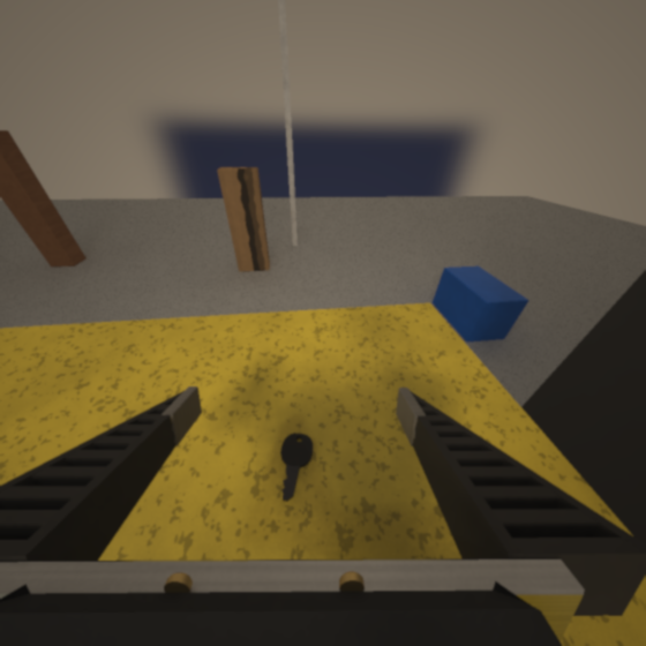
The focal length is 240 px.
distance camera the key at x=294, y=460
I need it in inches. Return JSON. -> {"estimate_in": 6.2}
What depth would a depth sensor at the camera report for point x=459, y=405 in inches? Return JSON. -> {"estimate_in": 7.7}
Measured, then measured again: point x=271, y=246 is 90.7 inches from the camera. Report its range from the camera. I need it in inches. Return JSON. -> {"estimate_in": 90.7}
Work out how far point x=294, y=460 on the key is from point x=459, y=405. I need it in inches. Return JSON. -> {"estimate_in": 5.4}
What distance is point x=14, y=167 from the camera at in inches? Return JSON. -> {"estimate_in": 59.7}
